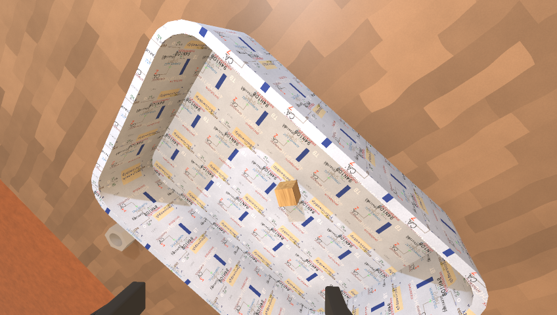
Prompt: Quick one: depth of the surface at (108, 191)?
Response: Somewhere near 24.6 centimeters.

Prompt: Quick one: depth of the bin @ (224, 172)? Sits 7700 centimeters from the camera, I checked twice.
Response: That 7700 centimeters doesn't fit this picture. I'd estimate 27.1 centimeters.

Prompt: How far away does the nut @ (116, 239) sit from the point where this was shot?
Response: Maybe 35.6 centimeters.

